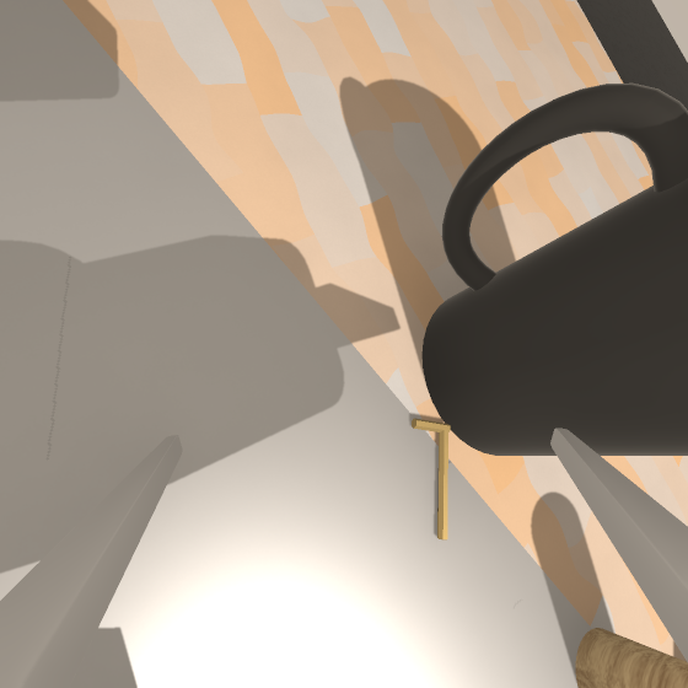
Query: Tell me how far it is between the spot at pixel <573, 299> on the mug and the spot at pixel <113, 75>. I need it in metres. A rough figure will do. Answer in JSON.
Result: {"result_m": 0.17}
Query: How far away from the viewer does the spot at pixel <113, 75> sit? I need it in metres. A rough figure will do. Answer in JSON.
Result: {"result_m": 0.14}
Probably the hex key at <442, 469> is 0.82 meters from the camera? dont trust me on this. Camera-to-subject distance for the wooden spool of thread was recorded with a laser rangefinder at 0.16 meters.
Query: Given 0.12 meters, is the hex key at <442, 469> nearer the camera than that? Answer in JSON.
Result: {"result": false}
